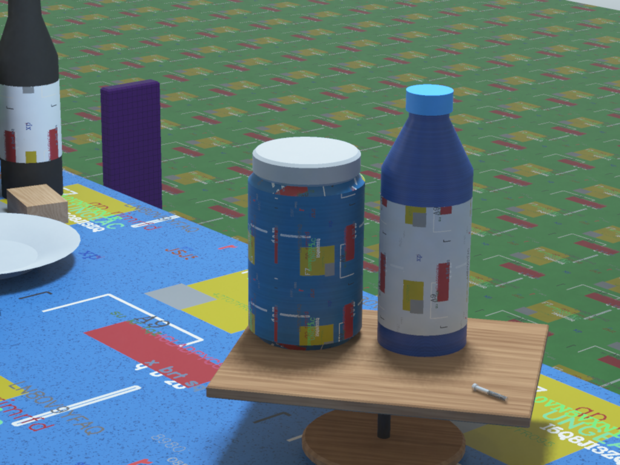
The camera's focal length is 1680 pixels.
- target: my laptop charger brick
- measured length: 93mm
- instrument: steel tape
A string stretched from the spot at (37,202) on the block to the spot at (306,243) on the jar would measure 550mm.
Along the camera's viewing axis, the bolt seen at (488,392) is 1028mm out.
